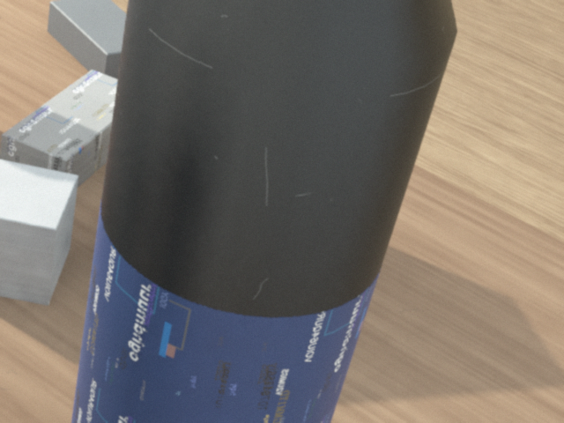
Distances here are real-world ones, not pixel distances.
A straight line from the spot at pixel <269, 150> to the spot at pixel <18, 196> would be 26.4 cm long.
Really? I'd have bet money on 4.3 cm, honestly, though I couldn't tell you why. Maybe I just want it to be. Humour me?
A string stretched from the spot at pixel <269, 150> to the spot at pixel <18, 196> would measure 26.4 cm.
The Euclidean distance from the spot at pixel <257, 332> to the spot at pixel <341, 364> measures 4.3 cm.
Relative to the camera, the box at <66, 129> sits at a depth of 59.1 cm.
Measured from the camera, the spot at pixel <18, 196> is 50.3 cm away.
